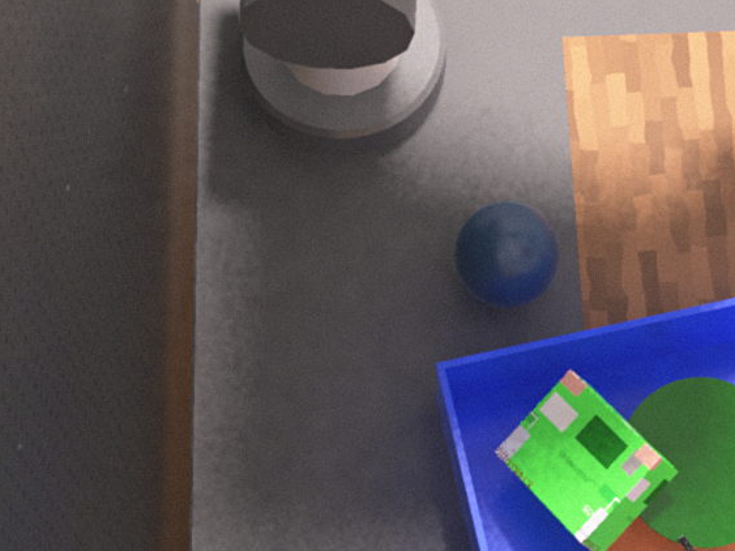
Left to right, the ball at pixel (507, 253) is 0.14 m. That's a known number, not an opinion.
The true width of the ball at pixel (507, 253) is 0.14 m.
